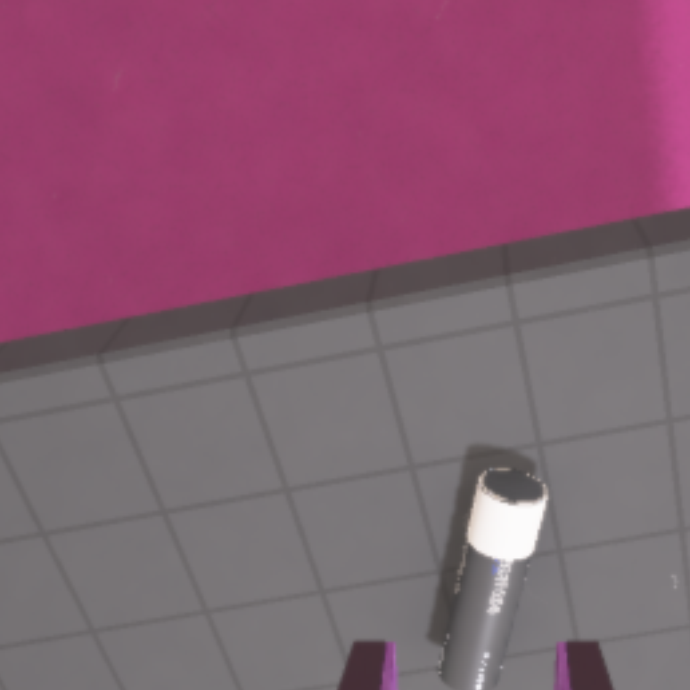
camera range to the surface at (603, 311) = 0.246 metres.
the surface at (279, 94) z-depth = 1.158 metres.
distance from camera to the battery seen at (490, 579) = 0.257 metres.
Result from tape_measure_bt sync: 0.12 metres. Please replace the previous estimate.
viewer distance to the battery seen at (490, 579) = 0.12 metres.
